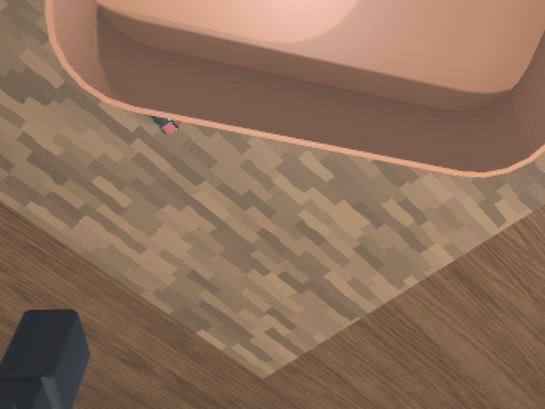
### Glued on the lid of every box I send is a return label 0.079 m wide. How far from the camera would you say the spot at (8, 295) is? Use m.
1.52 m

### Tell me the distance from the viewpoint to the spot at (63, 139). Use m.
0.558 m

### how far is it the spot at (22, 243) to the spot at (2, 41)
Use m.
0.986 m

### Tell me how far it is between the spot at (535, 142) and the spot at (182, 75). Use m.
0.233 m

